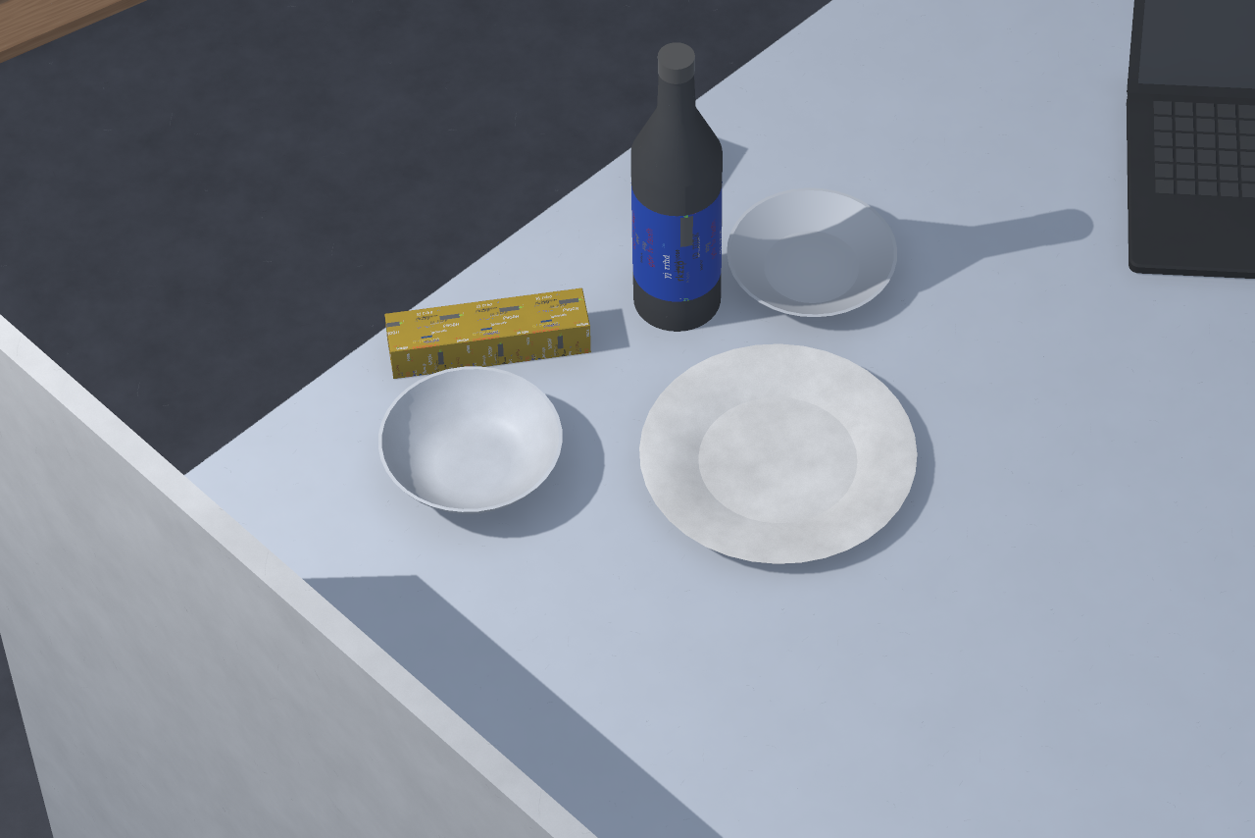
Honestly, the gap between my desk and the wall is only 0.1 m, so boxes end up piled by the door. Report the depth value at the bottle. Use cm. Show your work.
Physical size ≈ 7.5 cm
Opposite edges: (631, 186), (722, 186)
Size in pixels = 722 - 631 = 91 px
Focal length ≈ 3630 px
Depth = focal length * physical size / size in pixels = 3630 * 7.5 / 91 = 299.2 cm
